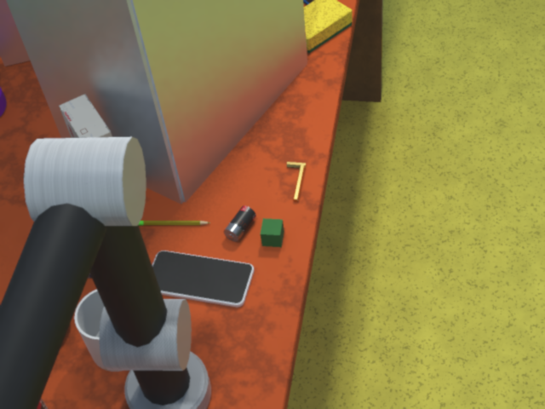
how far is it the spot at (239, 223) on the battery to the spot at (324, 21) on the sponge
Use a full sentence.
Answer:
The vector from the spot at (239, 223) on the battery to the spot at (324, 21) on the sponge has a length of 455 mm.
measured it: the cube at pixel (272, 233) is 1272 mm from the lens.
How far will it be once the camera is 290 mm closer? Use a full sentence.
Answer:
That would be 982 mm.
